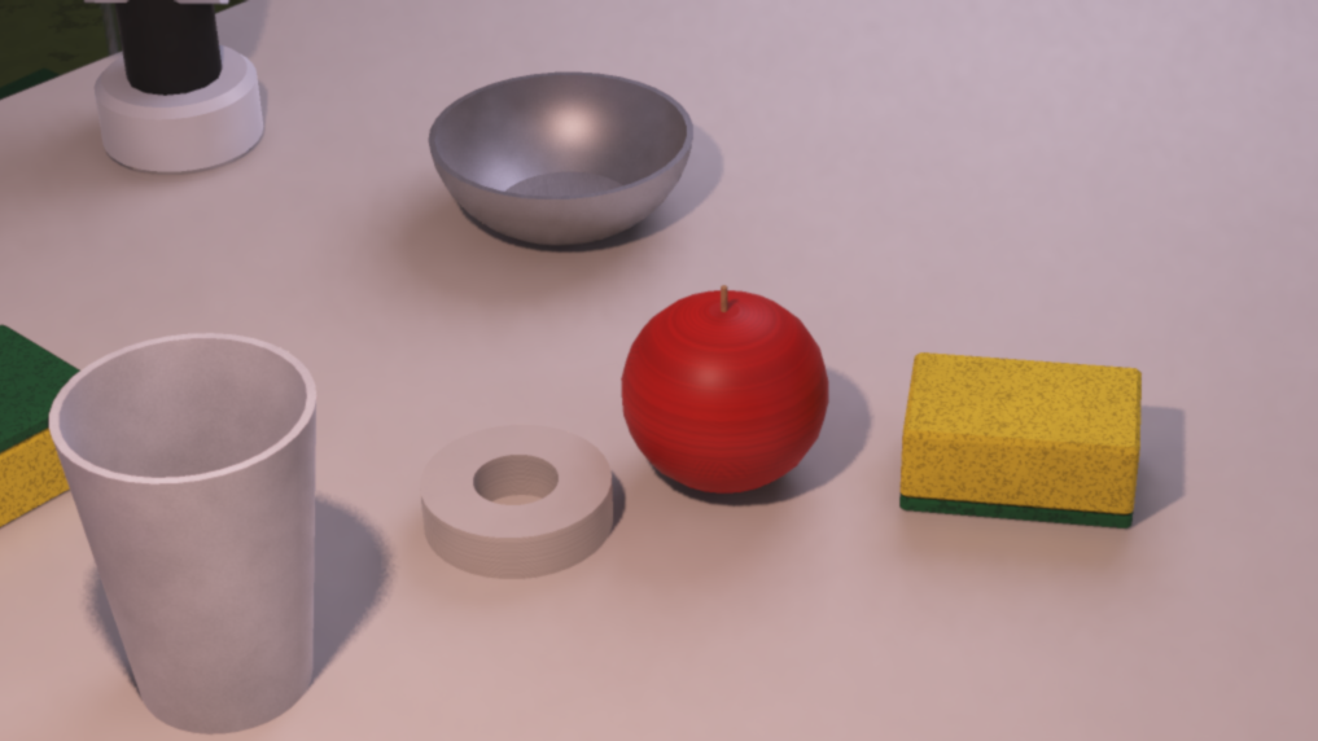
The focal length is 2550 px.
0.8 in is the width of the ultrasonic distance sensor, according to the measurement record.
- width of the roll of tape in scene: 2.8 in
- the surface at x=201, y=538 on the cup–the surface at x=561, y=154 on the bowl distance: 16.2 in
